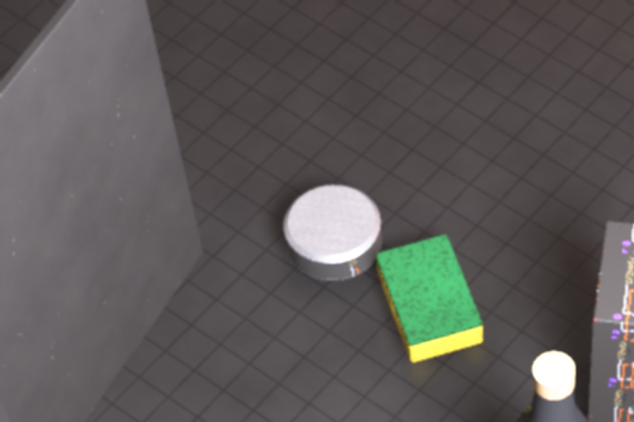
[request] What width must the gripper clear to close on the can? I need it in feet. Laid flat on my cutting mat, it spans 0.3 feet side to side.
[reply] 0.3 feet
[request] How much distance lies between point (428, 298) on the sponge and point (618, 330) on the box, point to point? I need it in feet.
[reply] 0.9 feet
